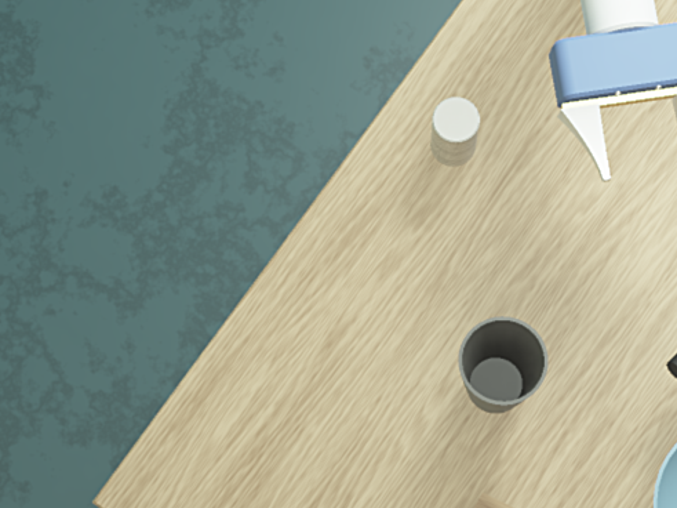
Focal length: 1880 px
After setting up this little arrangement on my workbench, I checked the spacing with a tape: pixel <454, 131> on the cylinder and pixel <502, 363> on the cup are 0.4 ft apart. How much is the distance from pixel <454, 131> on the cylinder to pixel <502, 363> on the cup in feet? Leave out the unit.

0.4

